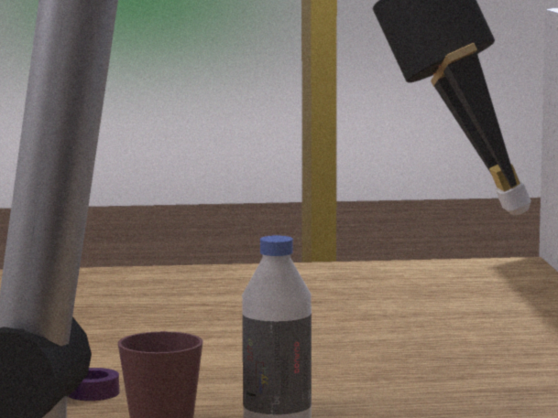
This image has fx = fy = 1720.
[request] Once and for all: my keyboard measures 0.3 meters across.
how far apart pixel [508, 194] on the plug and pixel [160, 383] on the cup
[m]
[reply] 0.4 meters
